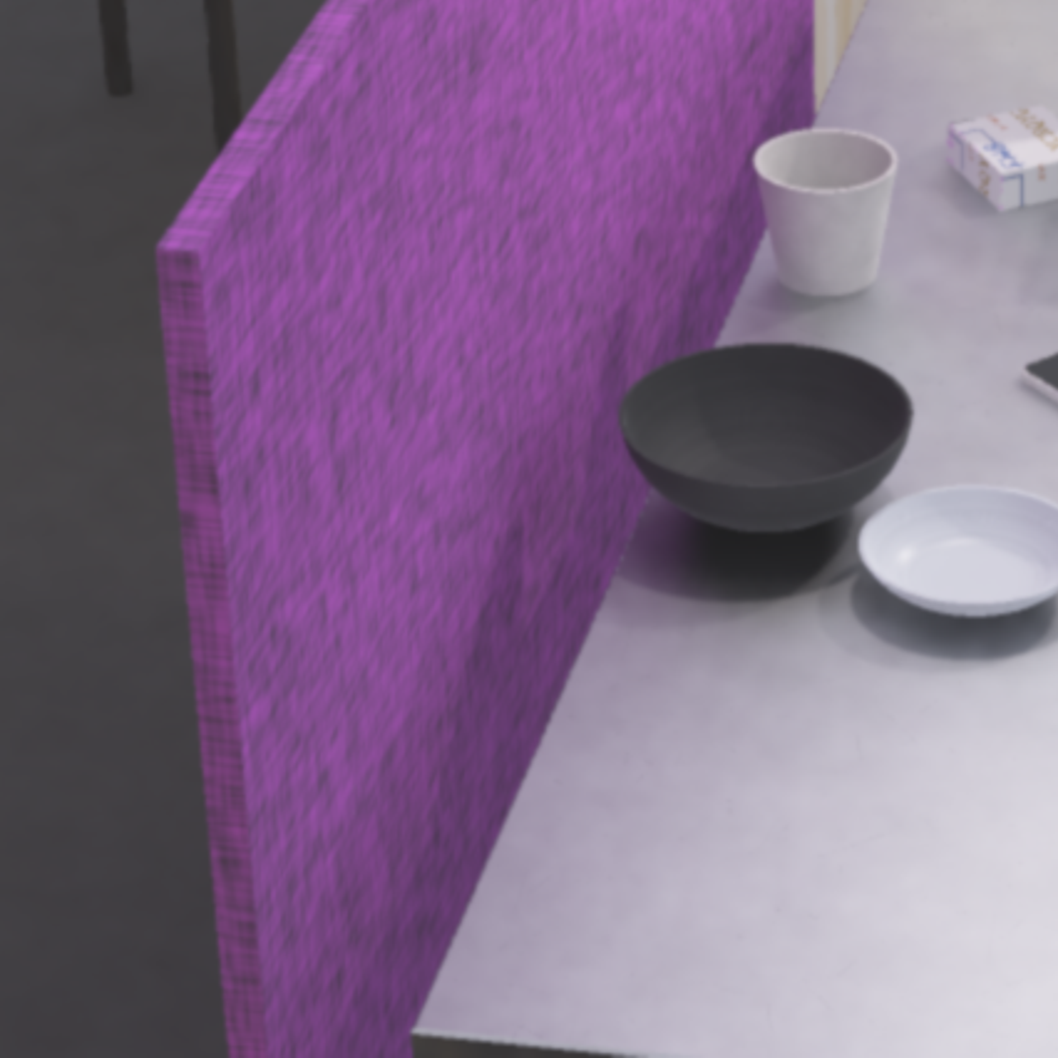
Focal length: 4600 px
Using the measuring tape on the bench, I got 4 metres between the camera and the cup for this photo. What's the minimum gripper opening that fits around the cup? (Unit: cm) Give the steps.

Depth ≈ 400.0 cm (as stated)
Opposite edges: (766, 212), (885, 212)
Size in the image = 885 − 766 = 119 px
Real size = depth × size in the image / focal length = 400.0 × 119 / 4600 = 10.3 cm
